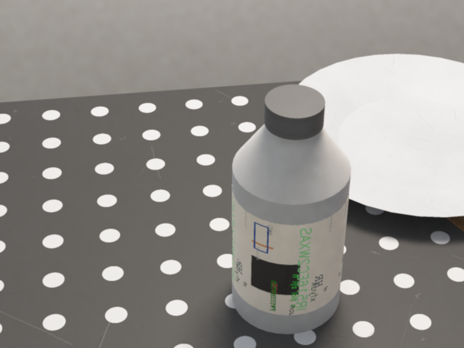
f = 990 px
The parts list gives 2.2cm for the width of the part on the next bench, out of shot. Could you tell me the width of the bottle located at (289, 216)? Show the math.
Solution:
Distance from the camera ≈ 51.4 cm
Edge pixels: (231, 208), (347, 210)
Size in the image = √((347 − 231)² + (210 − 208)²) = 116 px
True size = distance from the camera × size in the image / focal length = 51.4 × 116 / 990 = 6.0 cm
